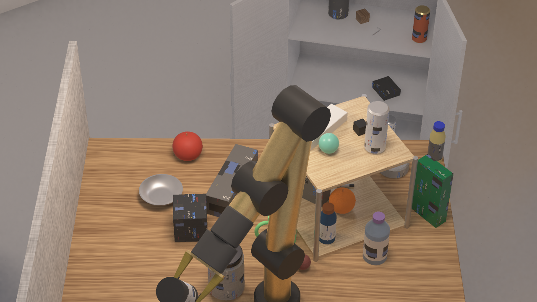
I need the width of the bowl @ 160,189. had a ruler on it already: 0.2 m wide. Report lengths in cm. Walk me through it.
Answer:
Actual size ~ 20.0 cm (as stated)
There's nothing to calculate: the width is 20.0 cm.
